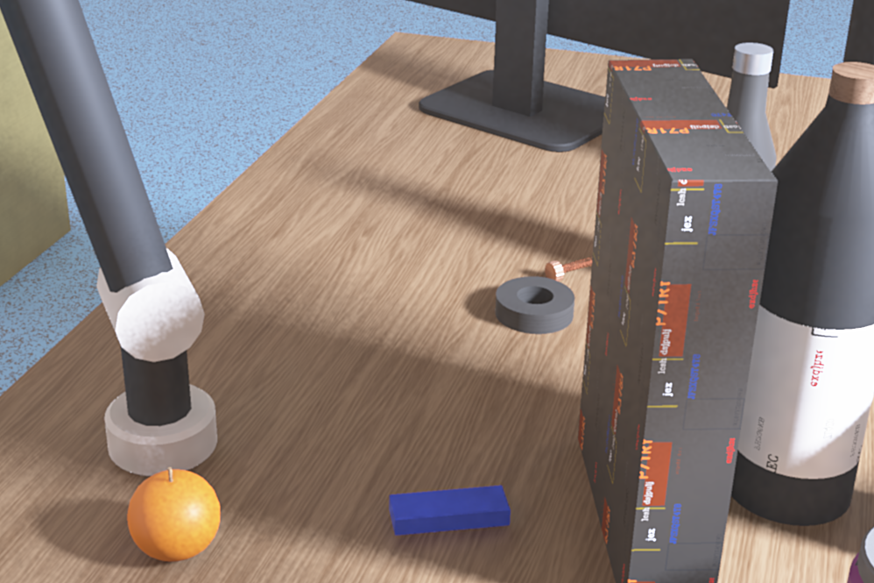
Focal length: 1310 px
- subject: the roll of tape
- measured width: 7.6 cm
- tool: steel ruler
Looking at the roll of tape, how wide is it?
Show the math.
Actual size = 7.6 cm, as given
Answer: 7.6 cm
